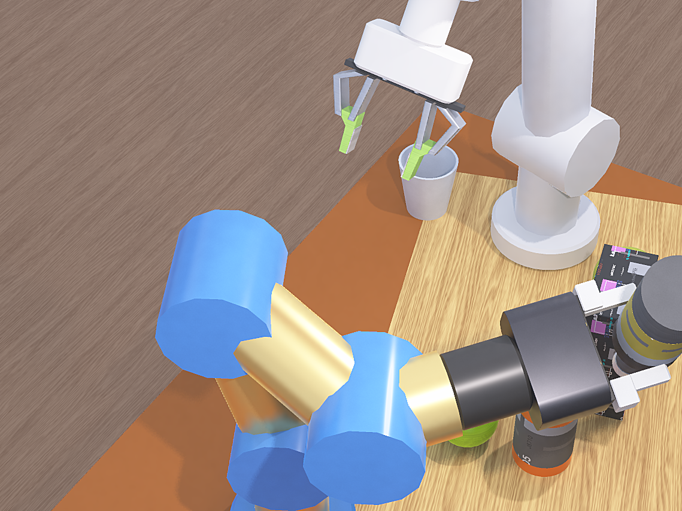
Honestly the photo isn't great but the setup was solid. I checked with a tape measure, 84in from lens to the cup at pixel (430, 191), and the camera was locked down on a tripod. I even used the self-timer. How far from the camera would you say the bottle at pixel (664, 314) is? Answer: About 50.2in.
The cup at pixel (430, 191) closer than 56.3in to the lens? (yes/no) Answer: No.
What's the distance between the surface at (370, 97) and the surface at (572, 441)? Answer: About 21.4in.
